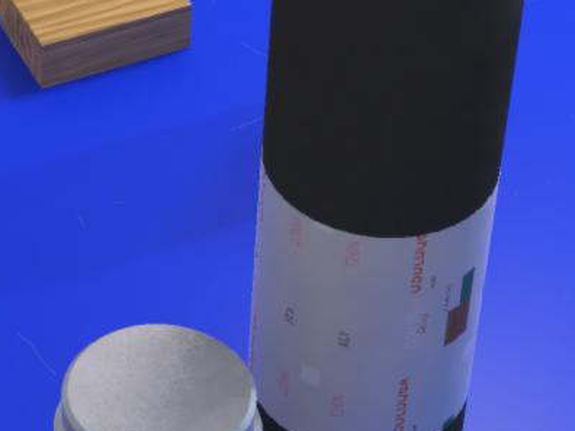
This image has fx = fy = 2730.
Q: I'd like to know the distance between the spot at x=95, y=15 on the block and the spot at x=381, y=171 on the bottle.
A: 34 centimeters.
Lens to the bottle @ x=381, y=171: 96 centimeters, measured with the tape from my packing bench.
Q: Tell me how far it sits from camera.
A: 96 centimeters.
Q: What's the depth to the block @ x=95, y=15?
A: 127 centimeters.
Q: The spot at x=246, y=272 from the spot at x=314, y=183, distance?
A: 22 centimeters.
